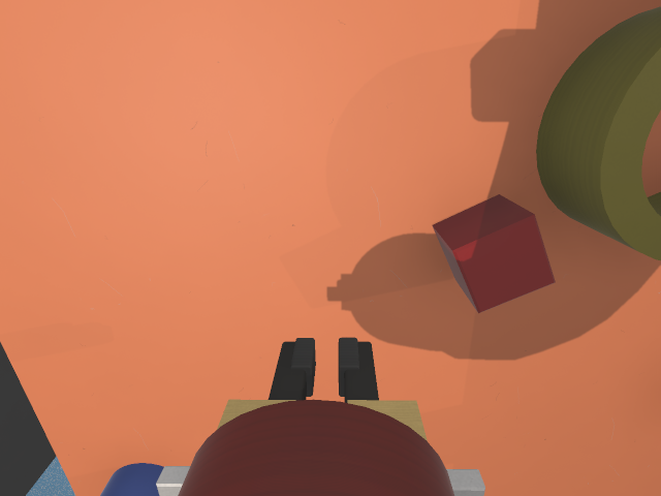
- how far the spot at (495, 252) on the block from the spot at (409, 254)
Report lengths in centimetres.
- roughly 5.3cm
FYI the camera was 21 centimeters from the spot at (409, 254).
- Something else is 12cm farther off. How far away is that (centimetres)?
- 33cm
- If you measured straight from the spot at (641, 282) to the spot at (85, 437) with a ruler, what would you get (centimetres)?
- roughly 40.5cm
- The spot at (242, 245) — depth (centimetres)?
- roughly 20.8cm
